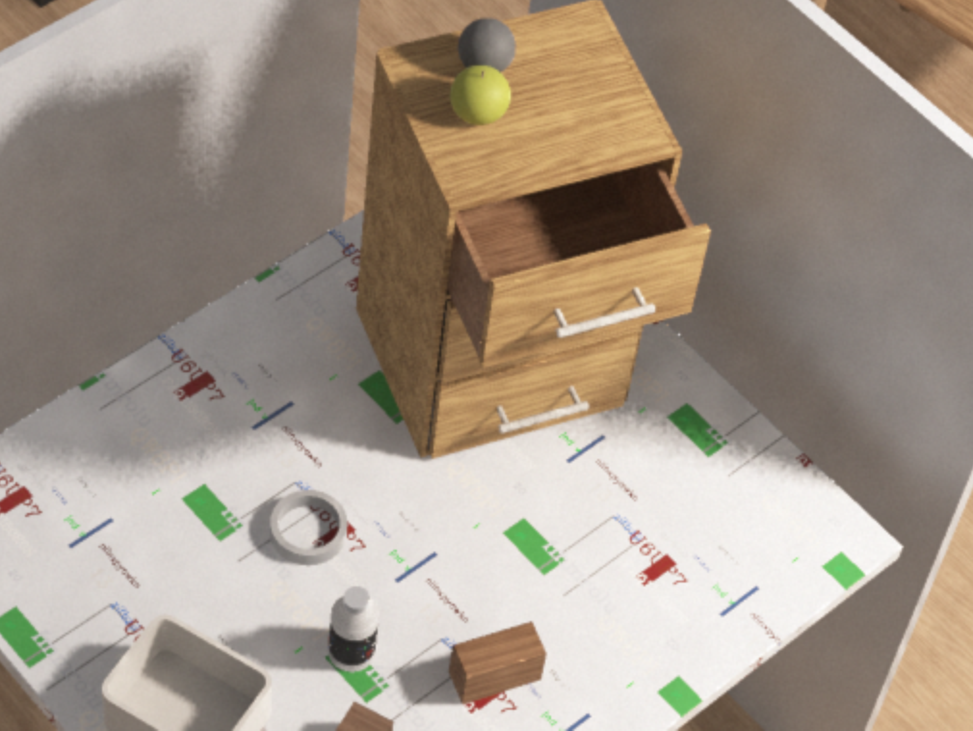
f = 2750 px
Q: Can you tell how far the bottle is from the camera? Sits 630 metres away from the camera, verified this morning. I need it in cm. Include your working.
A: 630 metres can't be right, so I'll go by the picture.
Actual size ≈ 5.4 cm
Edge pixels: (329, 627), (375, 630)
Size in pixels = √((375 - 329)² + (630 - 627)²) = 46 px
Depth = focal length · actual size / size in pixels = 2750 · 5.4 / 46 = 322.8 cm
